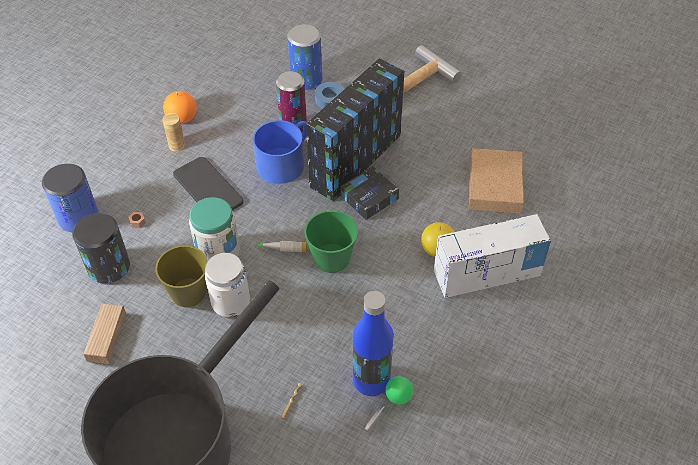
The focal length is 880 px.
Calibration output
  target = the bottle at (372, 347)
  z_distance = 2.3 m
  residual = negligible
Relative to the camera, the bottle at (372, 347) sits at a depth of 2.3 m.
